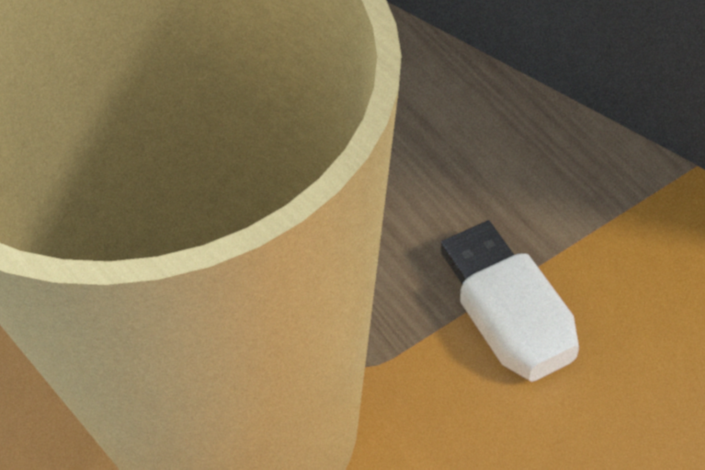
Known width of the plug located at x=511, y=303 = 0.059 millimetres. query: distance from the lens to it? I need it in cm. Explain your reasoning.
0.059 millimetres can't be right, so I'll go by the picture.
Physical size ≈ 1.7 cm
Edge pixels: (475, 322), (543, 276)
Size in the image = √((543 - 475)² + (322 - 276)²) = 82 px
Focal length ≈ 1130 px
Distance = focal length · physical size / size in the image = 1130 · 1.7 / 82 = 23.4 cm
